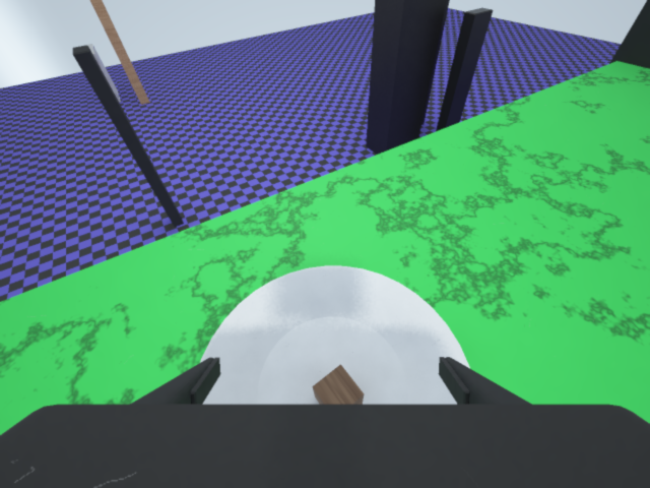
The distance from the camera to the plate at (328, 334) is 0.281 metres.
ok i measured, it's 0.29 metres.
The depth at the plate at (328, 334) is 0.29 metres.
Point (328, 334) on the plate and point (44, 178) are 2.604 metres apart.
